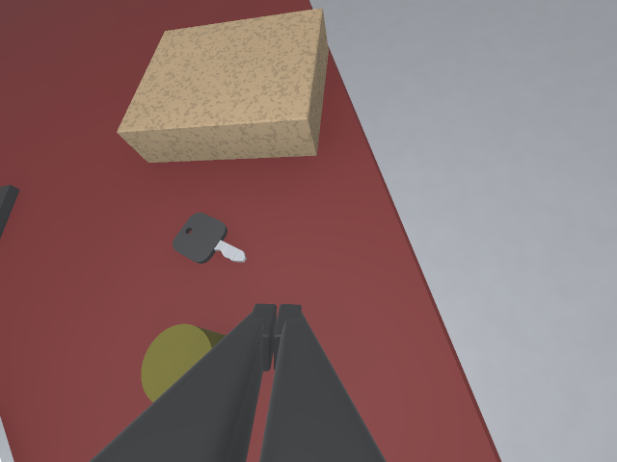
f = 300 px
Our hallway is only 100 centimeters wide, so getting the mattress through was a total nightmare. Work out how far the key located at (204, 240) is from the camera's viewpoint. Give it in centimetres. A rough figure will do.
17 centimeters
